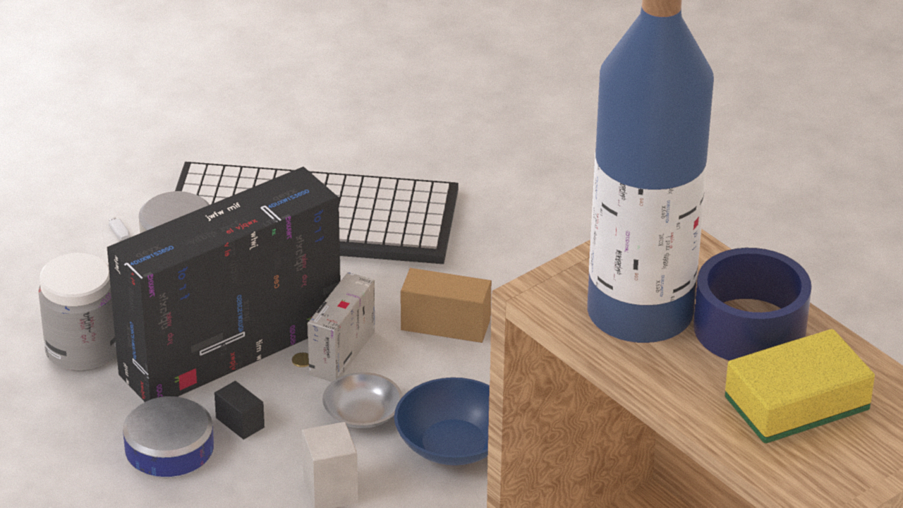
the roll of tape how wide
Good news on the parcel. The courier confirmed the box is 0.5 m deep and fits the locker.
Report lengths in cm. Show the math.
Distance from the camera ≈ 208.8 cm
Opposite edges: (696, 300), (808, 310)
Size in the image = sqrt((808 - 696)^2 + (310 - 300)^2) = 112 px
Focal length ≈ 2610 px
Physical size = distance from the camera * size in the image / focal length = 208.8 * 112 / 2610 = 9.0 cm
